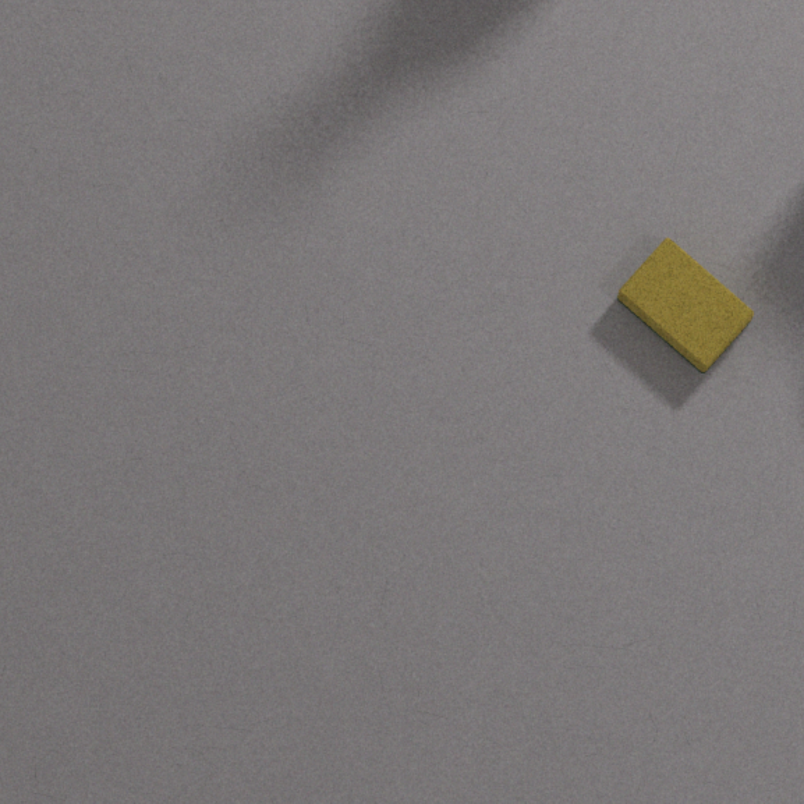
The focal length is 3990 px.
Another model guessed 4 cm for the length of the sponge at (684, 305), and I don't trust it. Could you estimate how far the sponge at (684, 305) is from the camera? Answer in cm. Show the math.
Real span ~ 8.5 cm
Edges: (641, 266), (729, 343)
Apparent span = sqrt((729 - 641)**2 + (343 - 266)**2) = 117 px
Depth = focal length * real span / apparent span = 3990 * 8.5 / 117 = 289.9 cm
